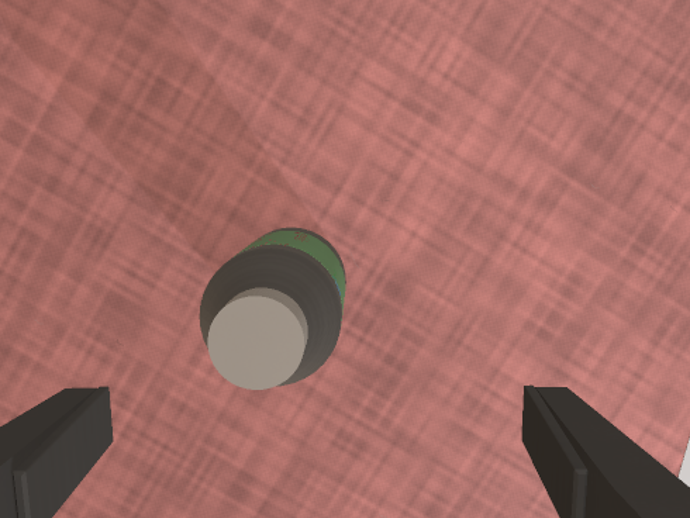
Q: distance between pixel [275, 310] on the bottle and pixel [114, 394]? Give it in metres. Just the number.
0.154

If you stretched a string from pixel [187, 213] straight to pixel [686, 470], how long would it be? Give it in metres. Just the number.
0.274

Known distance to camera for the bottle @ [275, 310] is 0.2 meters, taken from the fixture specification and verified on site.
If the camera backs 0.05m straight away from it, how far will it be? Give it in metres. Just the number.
0.25

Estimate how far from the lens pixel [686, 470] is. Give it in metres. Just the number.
0.316

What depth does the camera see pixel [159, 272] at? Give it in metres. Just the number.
0.307

